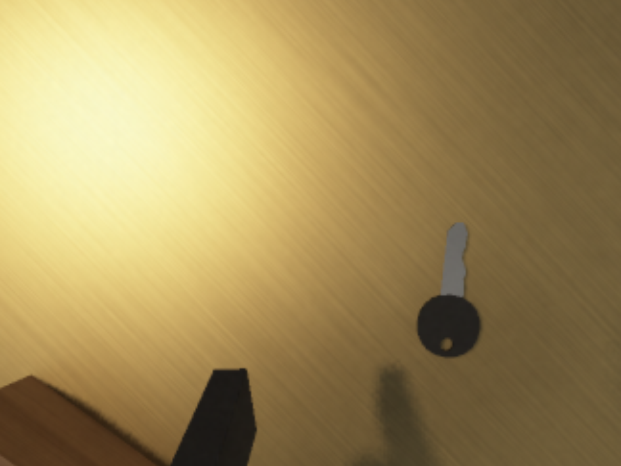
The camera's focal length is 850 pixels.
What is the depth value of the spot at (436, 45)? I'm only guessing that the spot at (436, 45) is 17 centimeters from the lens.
26.1 centimeters
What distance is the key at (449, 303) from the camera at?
25.7 centimeters
